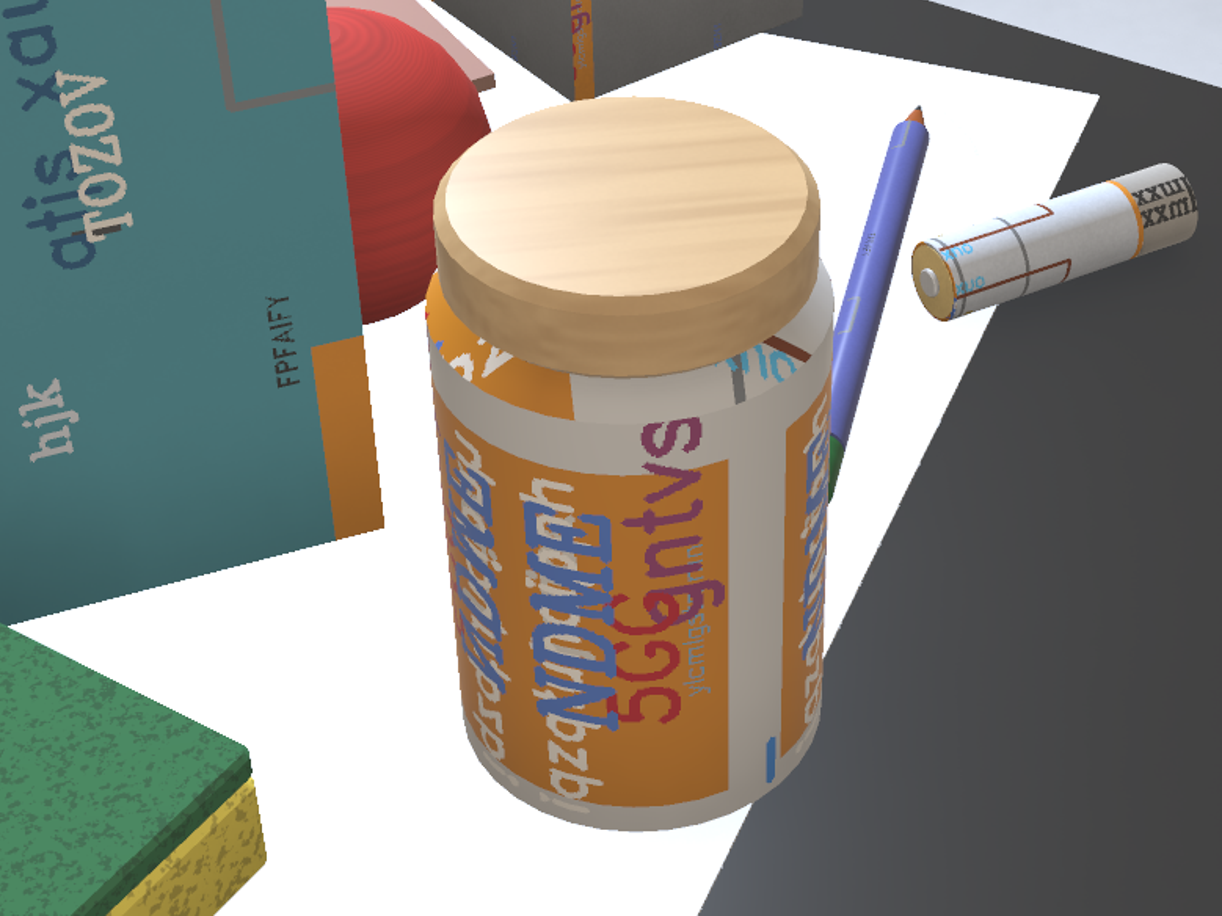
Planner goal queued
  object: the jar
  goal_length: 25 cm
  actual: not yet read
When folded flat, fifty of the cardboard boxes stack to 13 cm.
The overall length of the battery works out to 7 cm.
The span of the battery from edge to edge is 2 cm.
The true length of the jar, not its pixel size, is 12 cm.
